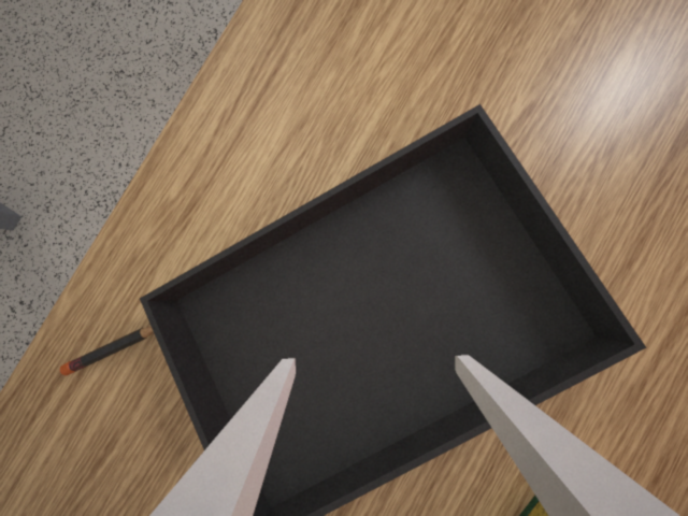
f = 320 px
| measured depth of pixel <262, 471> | 8.2 cm |
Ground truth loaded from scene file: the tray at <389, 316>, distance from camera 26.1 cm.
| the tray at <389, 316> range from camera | 26.1 cm |
